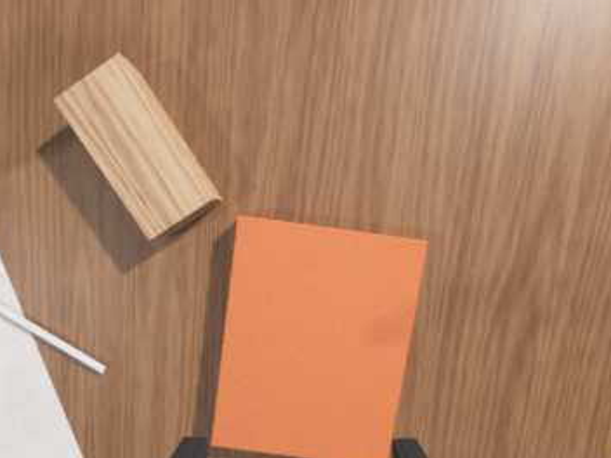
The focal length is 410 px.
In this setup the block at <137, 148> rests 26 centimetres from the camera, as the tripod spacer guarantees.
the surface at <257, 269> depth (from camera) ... 27.3 centimetres
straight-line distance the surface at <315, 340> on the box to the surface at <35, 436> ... 23.1 centimetres
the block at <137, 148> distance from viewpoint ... 26 centimetres
